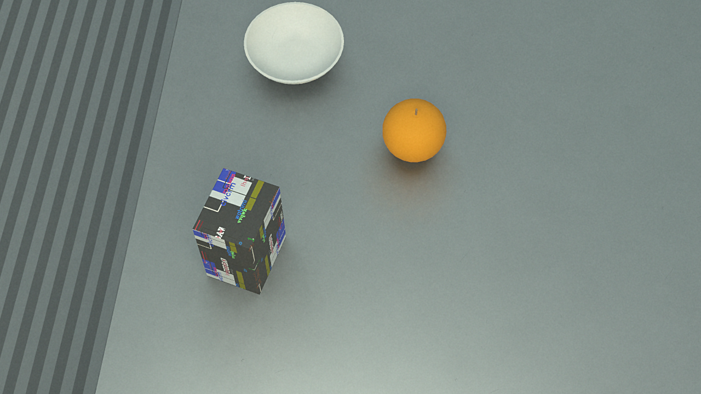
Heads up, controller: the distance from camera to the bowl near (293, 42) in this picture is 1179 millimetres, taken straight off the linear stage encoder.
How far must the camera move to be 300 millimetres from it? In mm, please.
879
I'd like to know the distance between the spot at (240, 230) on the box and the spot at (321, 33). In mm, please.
331
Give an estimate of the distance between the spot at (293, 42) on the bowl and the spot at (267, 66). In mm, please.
47
